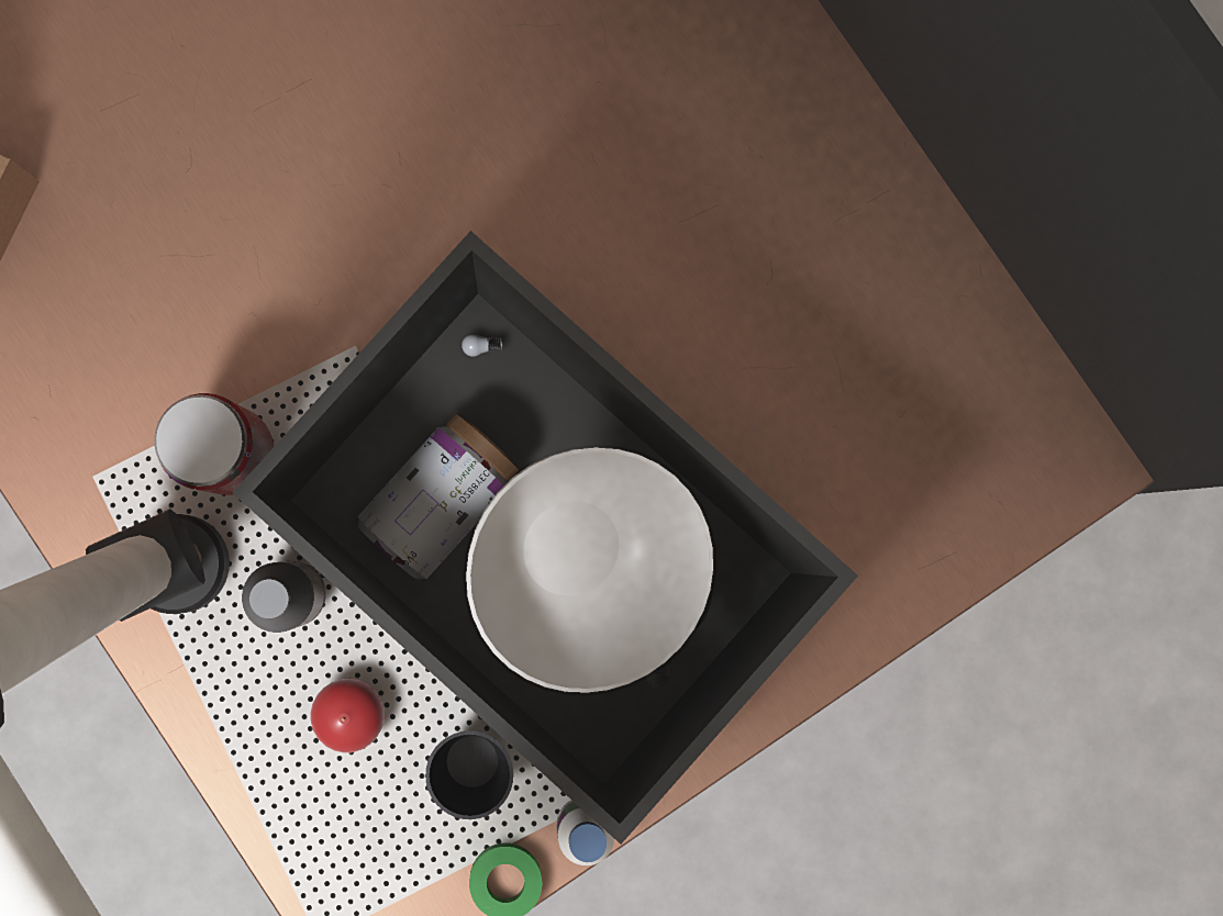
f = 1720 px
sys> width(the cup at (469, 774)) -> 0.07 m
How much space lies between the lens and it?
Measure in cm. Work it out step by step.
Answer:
Real size ≈ 7.0 cm (your figure)
Opposite edges: (425, 774), (512, 774)
Size in pixels = 512 - 425 = 87 px
Distance = focal length · real size / size in pixels = 1720 · 7.0 / 87 = 138.4 cm
